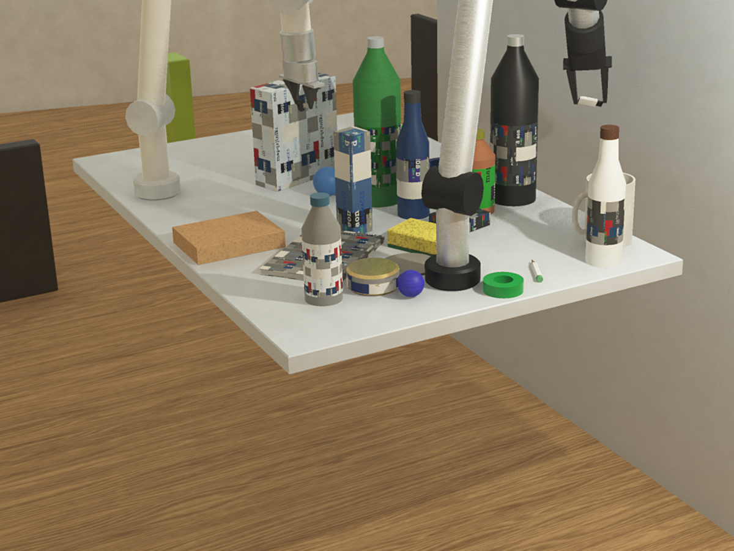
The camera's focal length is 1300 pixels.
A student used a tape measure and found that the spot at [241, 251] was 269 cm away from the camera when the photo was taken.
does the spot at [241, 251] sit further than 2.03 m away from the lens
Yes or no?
yes
